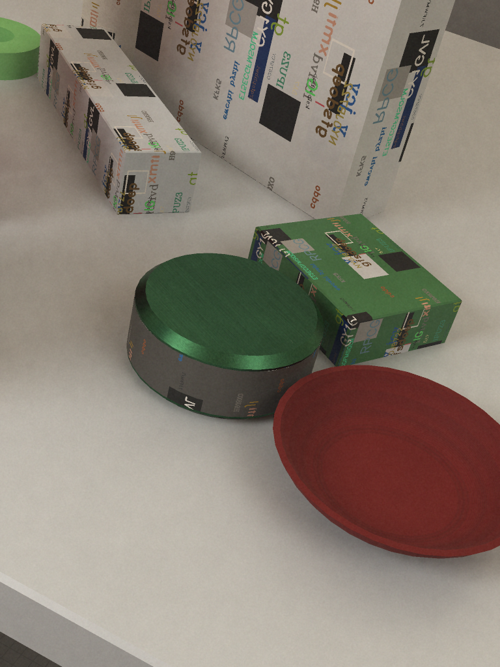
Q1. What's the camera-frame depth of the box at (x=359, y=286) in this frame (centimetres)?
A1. 45.2 centimetres

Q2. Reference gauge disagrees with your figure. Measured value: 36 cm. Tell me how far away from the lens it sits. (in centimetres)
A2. 36 centimetres

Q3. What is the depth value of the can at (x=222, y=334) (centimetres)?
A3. 30.6 centimetres

